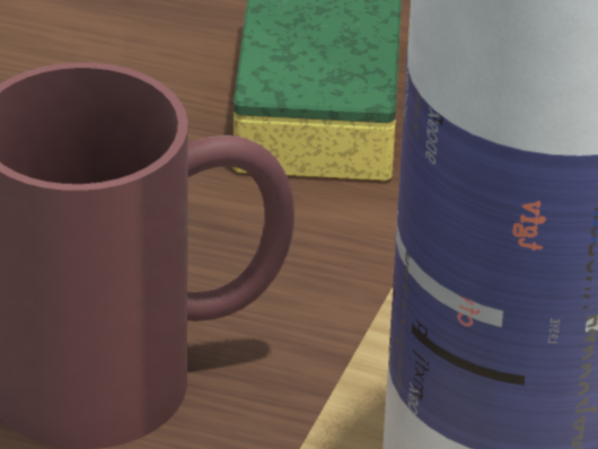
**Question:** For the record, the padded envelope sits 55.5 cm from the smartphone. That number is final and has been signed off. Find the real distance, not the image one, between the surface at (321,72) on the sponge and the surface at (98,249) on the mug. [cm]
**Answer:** About 19 centimetres

